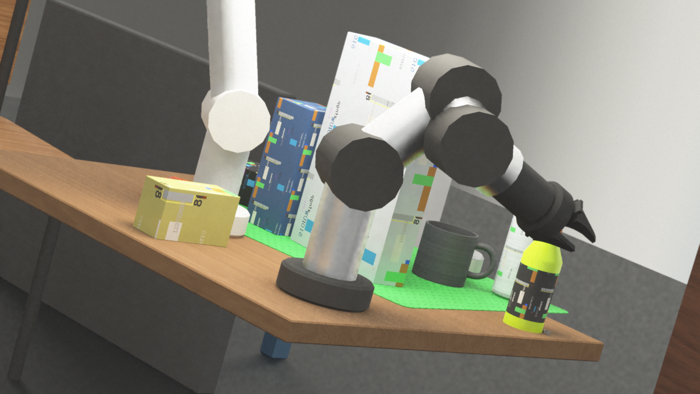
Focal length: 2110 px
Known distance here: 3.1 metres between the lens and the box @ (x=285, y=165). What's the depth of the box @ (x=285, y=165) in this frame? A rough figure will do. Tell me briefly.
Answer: It's 3.1 metres away.
